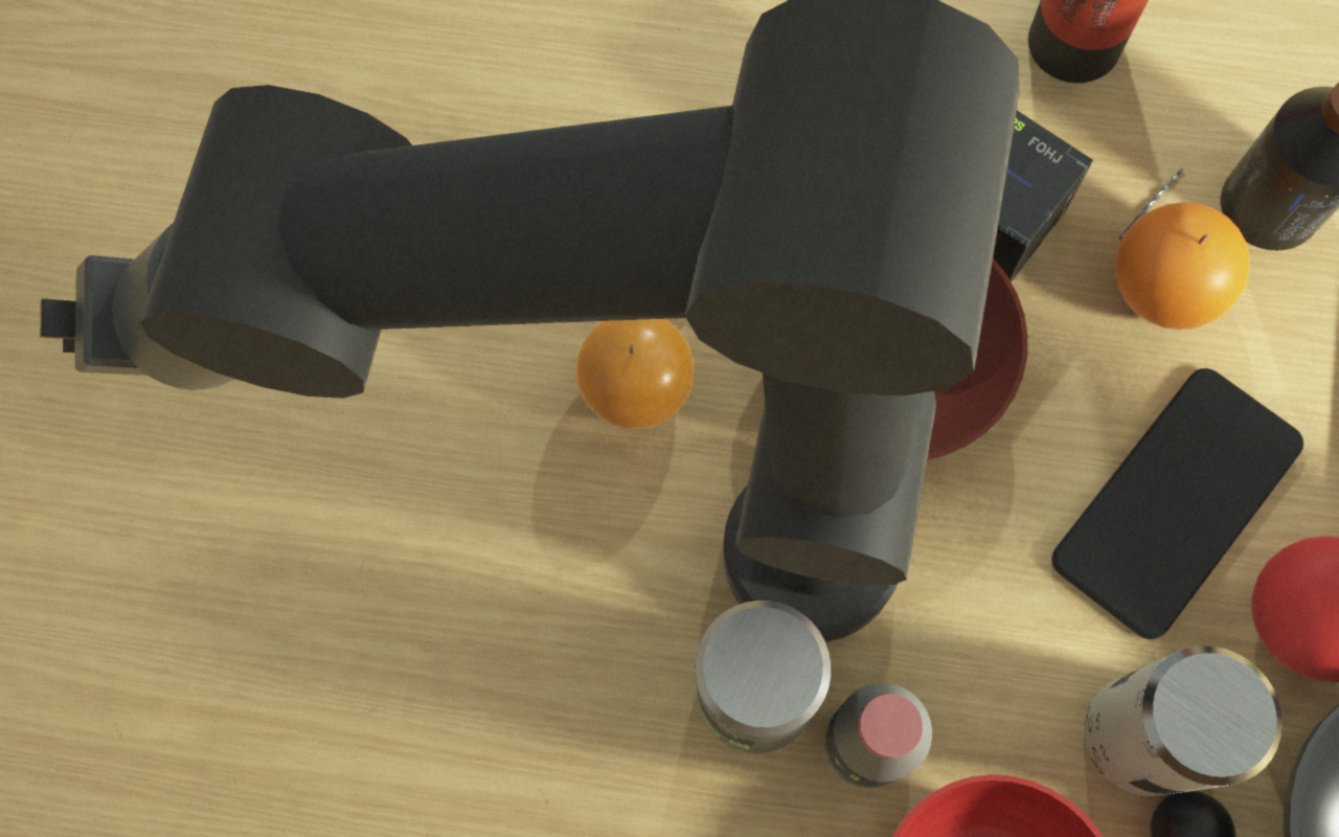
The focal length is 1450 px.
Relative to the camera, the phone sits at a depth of 83.7 cm.
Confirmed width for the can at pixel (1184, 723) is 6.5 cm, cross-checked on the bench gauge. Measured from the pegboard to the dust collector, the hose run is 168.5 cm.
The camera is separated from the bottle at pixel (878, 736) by 70.5 cm.
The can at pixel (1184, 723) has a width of 6.5 cm.
